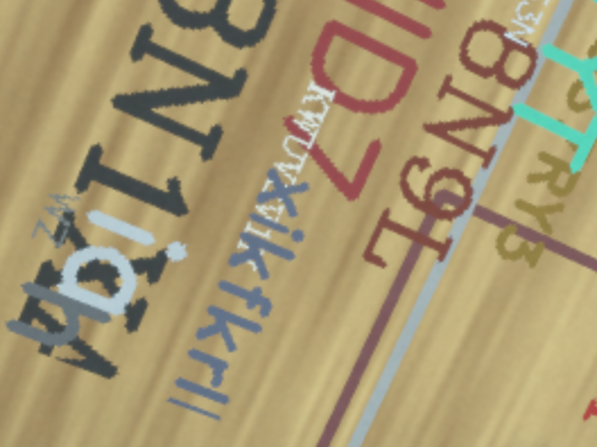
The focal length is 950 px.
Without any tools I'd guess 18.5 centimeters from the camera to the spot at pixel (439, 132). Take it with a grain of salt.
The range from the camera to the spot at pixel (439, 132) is 17 centimeters.
